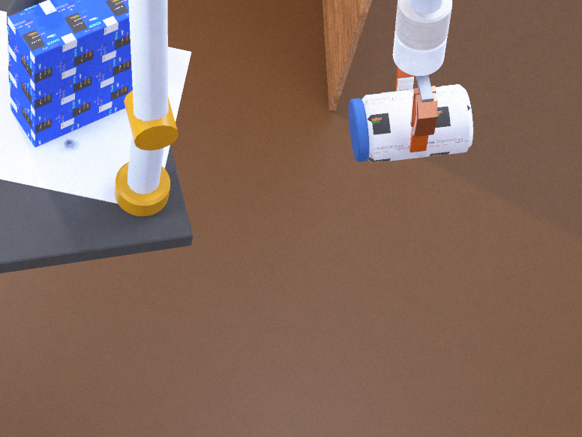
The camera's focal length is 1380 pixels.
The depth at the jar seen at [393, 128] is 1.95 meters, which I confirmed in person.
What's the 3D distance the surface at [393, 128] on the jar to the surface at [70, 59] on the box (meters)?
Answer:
~0.46 m
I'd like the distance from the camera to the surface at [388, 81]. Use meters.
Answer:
~3.44 m
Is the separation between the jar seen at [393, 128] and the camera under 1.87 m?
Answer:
No
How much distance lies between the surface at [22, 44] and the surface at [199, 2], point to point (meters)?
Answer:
~1.69 m
